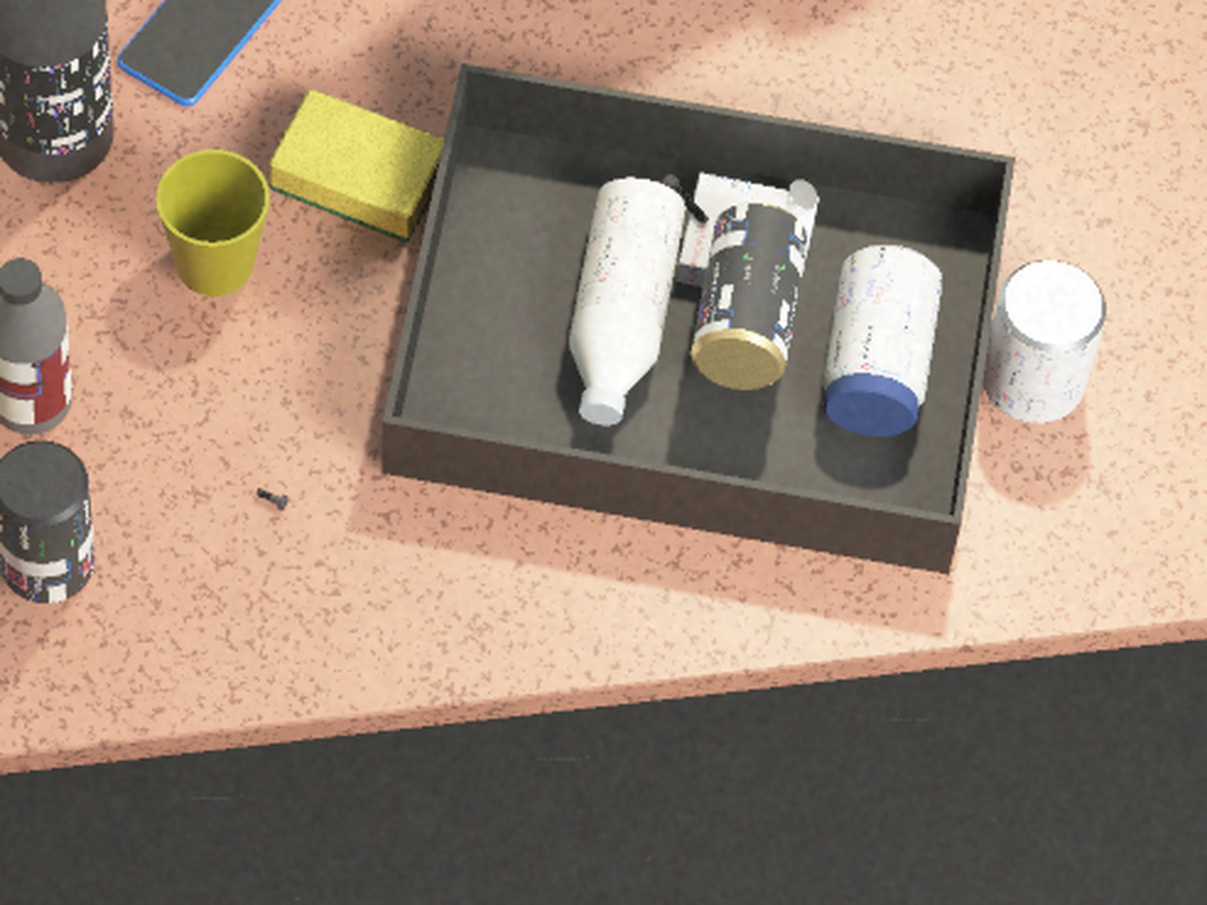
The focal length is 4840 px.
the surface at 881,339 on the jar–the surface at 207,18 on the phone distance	0.57 m.
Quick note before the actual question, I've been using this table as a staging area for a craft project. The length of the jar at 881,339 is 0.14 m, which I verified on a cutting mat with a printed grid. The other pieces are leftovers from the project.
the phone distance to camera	3.72 m.
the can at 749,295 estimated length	0.14 m.
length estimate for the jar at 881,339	0.14 m.
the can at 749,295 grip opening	0.07 m.
